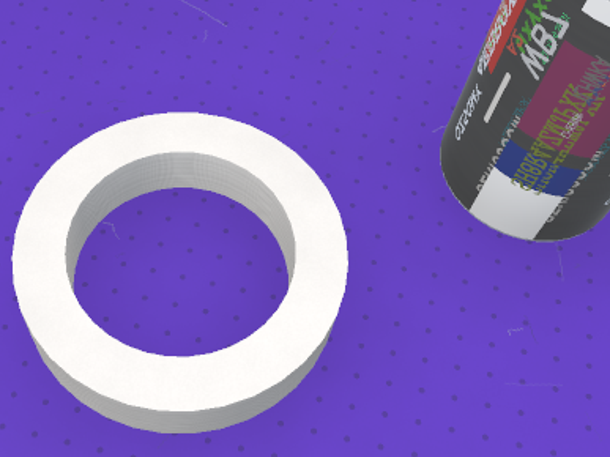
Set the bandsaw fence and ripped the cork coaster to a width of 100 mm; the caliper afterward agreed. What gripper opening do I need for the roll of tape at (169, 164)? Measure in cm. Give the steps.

Distance: about 28.2 cm
Opposite edges: (22, 213), (330, 328)
Span in pixels = sqrt((330 - 22)^2 + (328 - 213)^2) = 329 px
Focal length: about 870 px
Real span = distance * span in pixels / focal length = 28.2 * 329 / 870 = 10.7 cm
